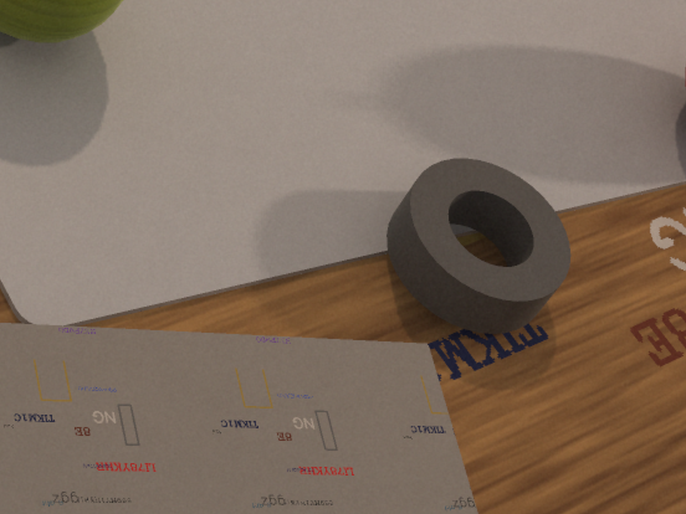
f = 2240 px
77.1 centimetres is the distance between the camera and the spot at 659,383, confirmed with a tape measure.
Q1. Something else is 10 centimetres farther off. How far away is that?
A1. 87.1 centimetres

